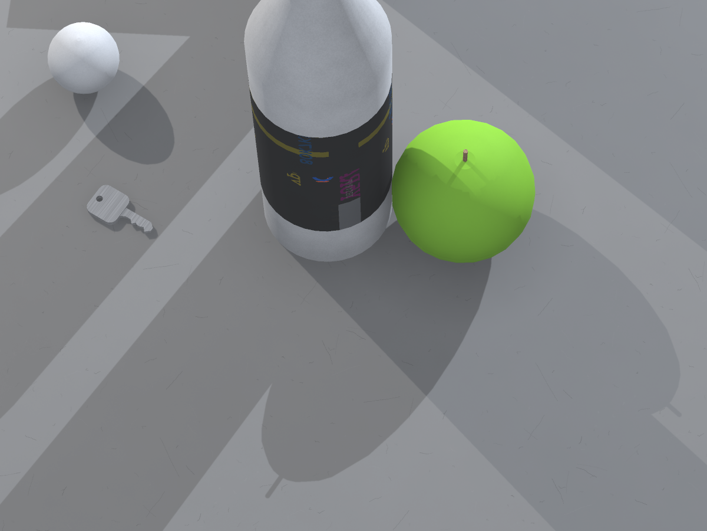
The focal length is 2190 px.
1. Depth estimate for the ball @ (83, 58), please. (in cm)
129 centimetres
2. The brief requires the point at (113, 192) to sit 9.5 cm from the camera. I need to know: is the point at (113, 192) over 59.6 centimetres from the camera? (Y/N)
Y
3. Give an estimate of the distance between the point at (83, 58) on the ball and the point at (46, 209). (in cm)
9.2 centimetres
